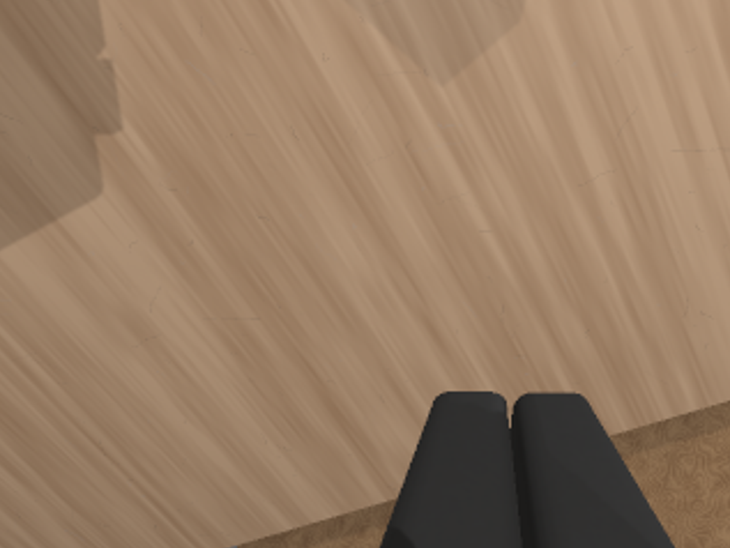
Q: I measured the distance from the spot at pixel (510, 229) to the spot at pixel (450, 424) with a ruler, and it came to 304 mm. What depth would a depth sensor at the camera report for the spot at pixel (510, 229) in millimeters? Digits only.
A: 393
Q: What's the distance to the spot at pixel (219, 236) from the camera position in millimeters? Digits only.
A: 399
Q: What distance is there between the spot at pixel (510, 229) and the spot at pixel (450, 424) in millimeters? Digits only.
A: 304
